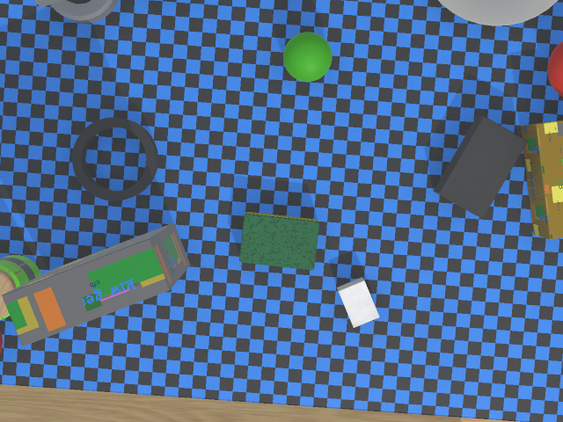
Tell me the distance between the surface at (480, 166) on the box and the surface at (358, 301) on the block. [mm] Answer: approx 212 mm
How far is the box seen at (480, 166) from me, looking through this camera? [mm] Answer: Roughly 1073 mm from the viewpoint.
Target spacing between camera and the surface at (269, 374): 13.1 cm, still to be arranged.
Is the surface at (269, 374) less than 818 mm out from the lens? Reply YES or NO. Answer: NO.
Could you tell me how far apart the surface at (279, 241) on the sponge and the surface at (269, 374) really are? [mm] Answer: Somewhere around 170 mm.
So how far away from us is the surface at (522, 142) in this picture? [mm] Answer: Around 1071 mm.
